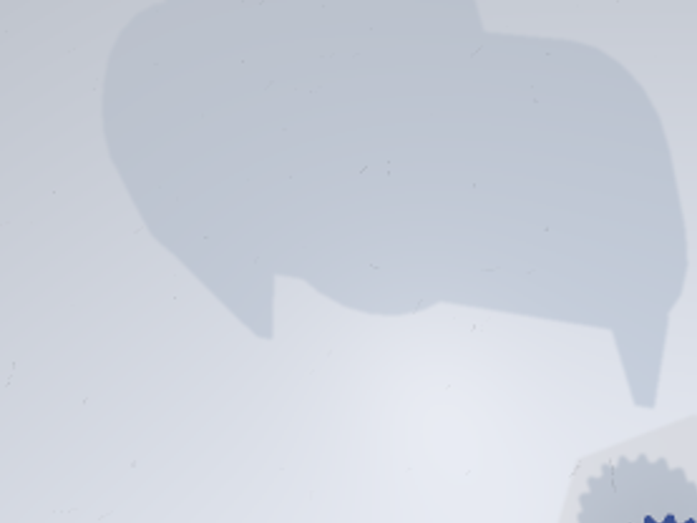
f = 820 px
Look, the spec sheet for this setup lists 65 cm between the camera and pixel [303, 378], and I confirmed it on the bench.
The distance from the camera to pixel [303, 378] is 65 cm.
